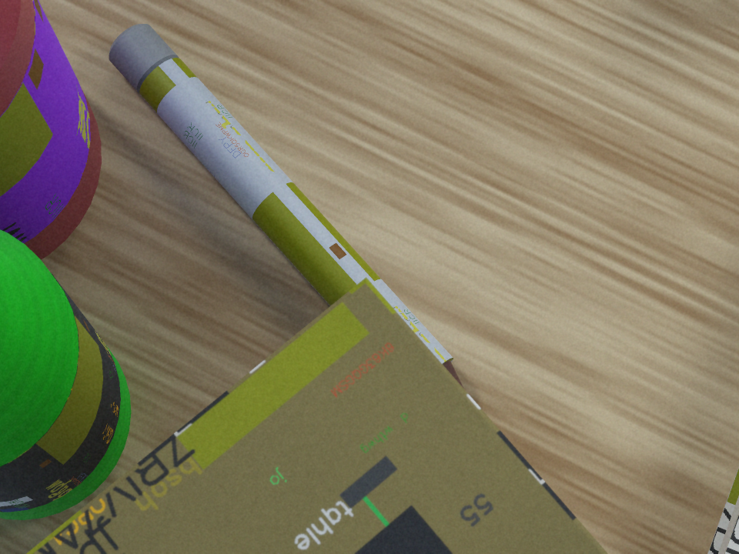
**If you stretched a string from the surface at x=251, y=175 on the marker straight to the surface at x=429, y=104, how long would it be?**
roughly 4.8 centimetres

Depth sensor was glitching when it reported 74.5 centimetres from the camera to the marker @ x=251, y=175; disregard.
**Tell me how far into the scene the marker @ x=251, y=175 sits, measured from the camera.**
roughly 36.4 centimetres

